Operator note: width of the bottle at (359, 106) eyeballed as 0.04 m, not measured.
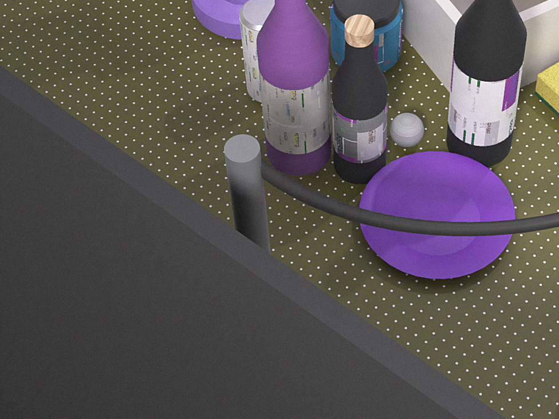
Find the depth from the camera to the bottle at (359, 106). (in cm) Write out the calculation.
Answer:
Actual span ≈ 5.8 cm
Opposite edges: (332, 99), (387, 99)
Span in the image = 387 - 332 = 55 px
Focal length ≈ 1350 px
Depth = focal length · actual span / span in the image = 1350 · 5.8 / 55 = 142.4 cm
